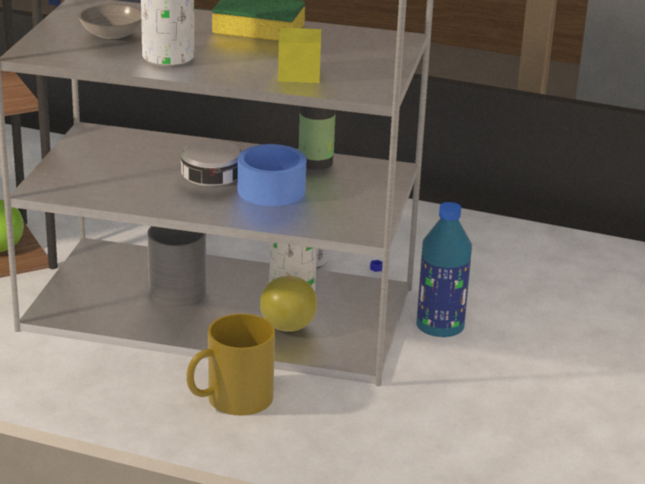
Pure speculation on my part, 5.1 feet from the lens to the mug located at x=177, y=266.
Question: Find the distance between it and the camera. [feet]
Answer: 6.7 feet.

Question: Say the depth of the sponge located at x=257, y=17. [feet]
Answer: 6.3 feet.

